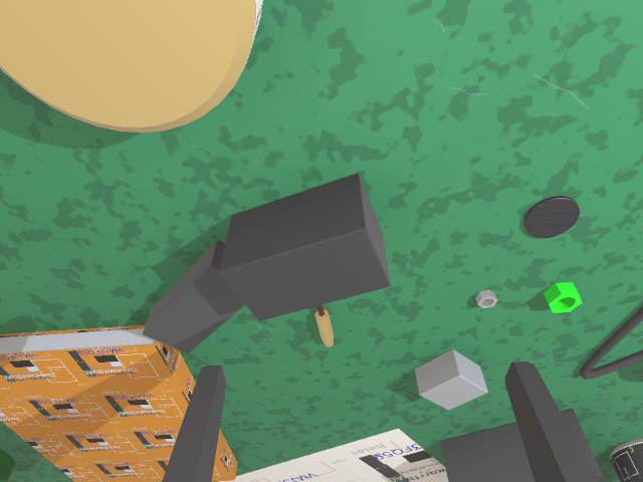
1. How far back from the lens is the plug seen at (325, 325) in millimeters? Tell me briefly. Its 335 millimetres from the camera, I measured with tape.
The plug seen at (325, 325) is at a depth of 335 millimetres.
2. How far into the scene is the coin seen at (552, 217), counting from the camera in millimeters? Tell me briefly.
Seen from the camera, the coin seen at (552, 217) lies at a depth of 277 millimetres.
